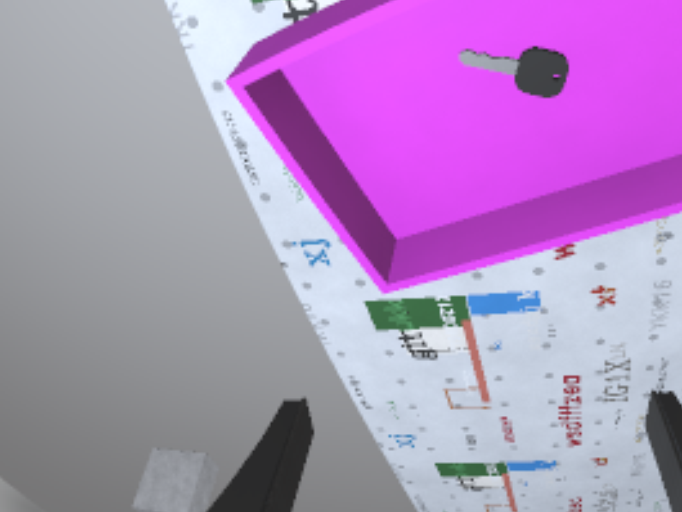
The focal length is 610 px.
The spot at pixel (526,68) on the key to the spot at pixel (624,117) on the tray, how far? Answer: 64 mm
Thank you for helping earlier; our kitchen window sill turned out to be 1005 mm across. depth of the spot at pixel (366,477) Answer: 2715 mm
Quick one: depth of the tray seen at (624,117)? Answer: 302 mm
